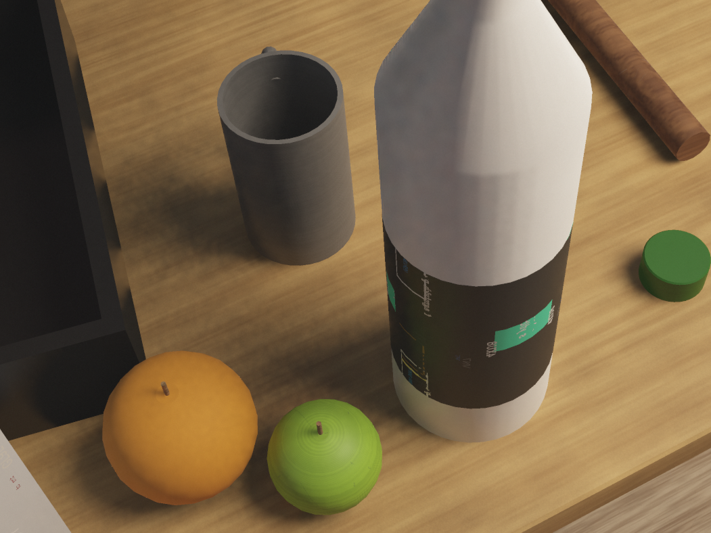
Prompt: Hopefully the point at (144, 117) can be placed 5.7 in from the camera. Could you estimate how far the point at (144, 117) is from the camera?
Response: About 31 in.

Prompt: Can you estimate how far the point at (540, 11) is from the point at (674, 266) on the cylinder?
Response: About 11.1 in.

